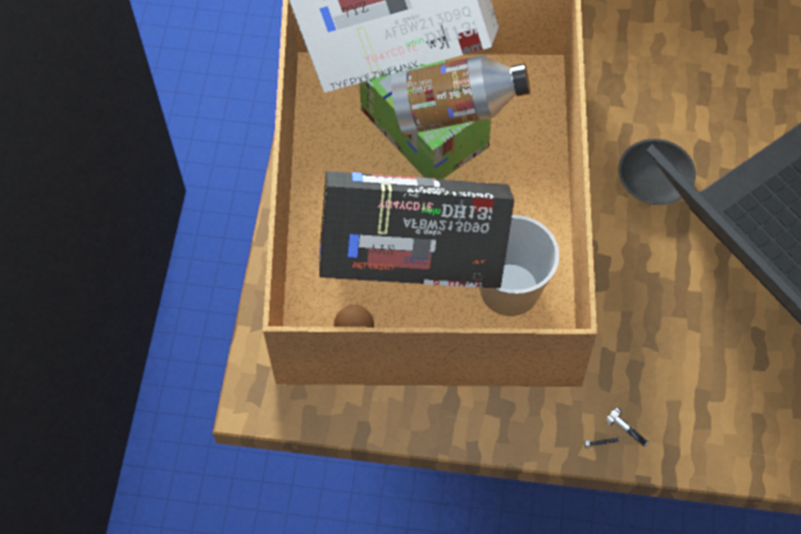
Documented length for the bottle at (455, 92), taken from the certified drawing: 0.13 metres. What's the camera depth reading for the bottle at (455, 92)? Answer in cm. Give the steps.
True size ~ 13.0 cm (your figure)
Opposite edges: (393, 105), (528, 78)
Apparent size = sqrt((528 - 393)**2 + (105 - 78)**2) = 138 px
Focal length ~ 1350 px
Distance = focal length * true size / apparent size = 1350 * 13.0 / 138 = 127.2 cm
